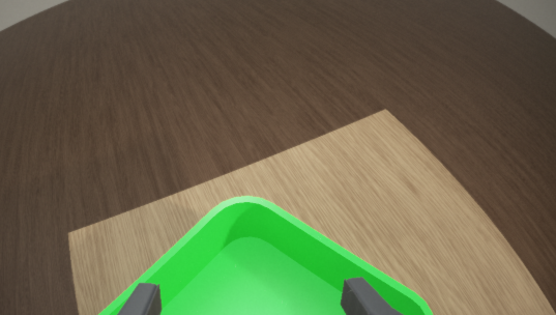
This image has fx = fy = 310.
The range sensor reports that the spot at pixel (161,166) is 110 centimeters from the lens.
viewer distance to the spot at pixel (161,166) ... 110 centimeters.
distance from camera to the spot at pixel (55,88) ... 146 centimeters.
